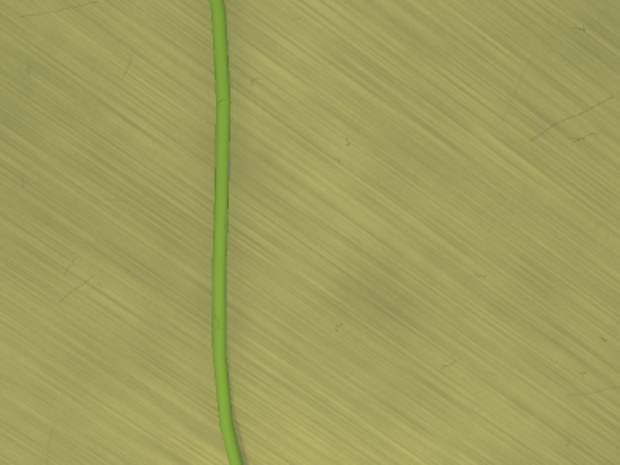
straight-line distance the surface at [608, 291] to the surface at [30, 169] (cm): 18.3
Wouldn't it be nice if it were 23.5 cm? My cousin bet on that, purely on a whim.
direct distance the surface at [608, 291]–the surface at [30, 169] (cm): 18.3
